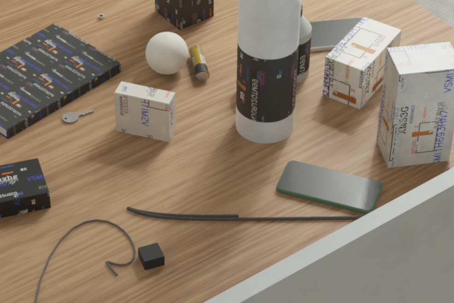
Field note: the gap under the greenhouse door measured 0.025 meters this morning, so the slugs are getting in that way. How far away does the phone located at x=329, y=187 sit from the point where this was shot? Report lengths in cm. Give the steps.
Real size ≈ 14.2 cm
Edge pixels: (281, 175), (377, 199)
Apparent size = √((377 − 281)² + (199 − 175)²) = 99 px
Focal length ≈ 1300 px
Depth = focal length × real size ÷ apparent size = 1300 × 14.2 ÷ 99 = 186.5 cm
